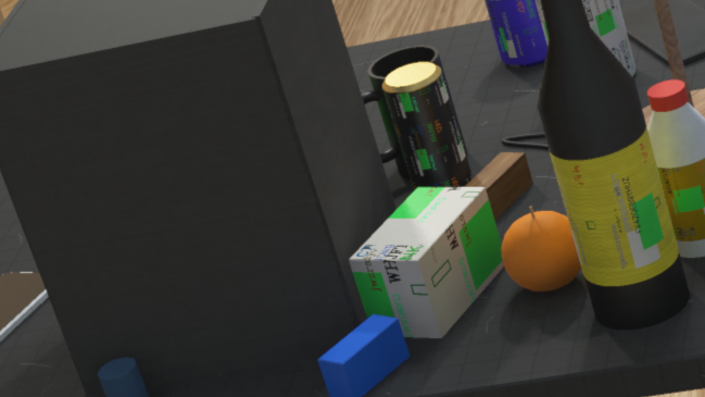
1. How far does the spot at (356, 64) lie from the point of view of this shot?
2.6 metres
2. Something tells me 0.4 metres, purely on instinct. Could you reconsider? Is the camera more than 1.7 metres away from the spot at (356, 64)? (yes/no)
Yes
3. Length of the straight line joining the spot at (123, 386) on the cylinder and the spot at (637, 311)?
0.4 metres
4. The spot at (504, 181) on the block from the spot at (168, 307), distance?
0.3 metres
